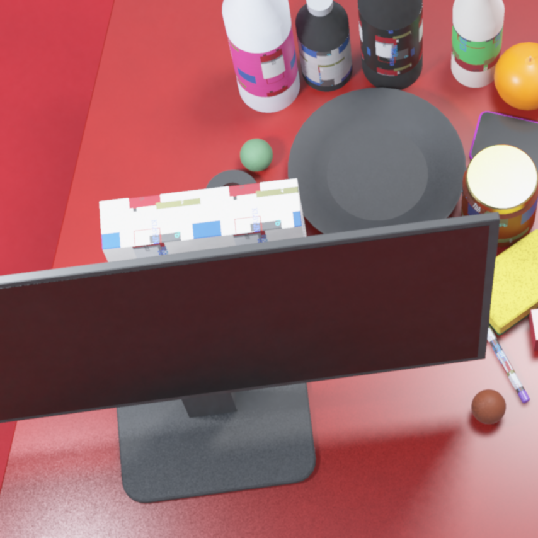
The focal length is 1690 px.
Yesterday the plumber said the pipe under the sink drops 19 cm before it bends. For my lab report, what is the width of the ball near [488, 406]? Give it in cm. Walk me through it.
Depth: about 190.7 cm
Edges: (471, 406), (505, 406)
Span in pixels = 505 - 471 = 34 px
Physical span = depth * span in pixels / focal length = 190.7 * 34 / 1690 = 3.8 cm
